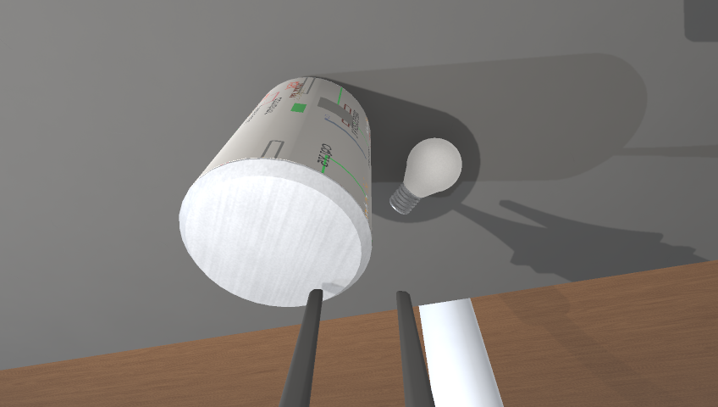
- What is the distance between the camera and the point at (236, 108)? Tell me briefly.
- 209 mm or so.
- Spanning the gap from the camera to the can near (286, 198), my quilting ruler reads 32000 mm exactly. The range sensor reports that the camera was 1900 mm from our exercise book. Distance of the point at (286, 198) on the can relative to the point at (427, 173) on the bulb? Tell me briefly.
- Straight line: 106 mm.
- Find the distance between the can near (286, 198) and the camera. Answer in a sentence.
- About 113 mm, going by the photo. Is 32000 mm a typo?
